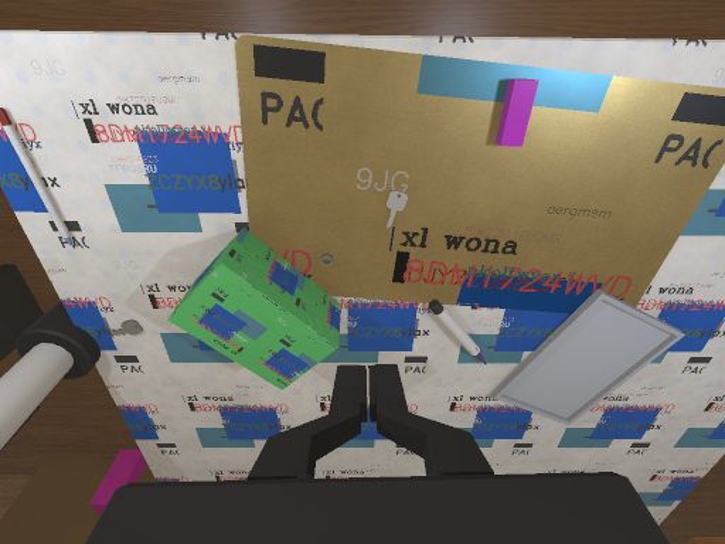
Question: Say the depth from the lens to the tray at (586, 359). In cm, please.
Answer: 50.5 centimetres or so.

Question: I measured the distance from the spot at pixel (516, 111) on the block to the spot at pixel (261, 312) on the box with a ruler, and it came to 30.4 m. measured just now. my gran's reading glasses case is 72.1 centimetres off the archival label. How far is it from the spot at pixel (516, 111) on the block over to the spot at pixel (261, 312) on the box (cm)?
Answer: 30.4 m can't be right. It looks like about 30.4 centimetres.

